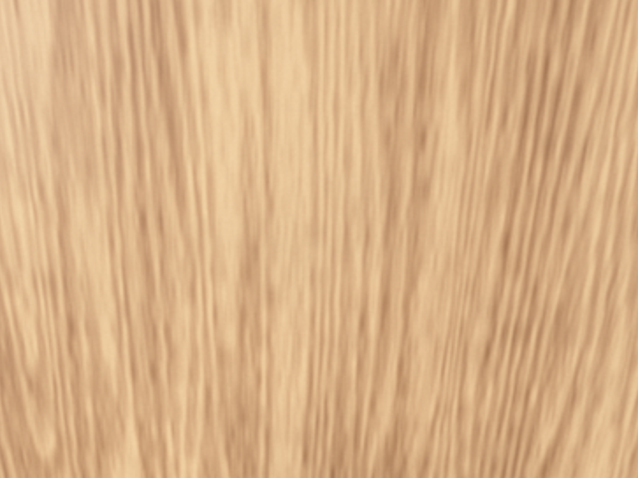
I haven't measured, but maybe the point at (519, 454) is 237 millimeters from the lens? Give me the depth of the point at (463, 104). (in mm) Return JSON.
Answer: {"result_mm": 233}
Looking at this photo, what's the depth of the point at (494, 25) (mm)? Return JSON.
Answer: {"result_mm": 222}
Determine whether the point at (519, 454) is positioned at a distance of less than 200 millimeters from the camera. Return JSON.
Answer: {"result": false}
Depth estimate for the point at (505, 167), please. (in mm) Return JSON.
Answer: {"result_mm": 240}
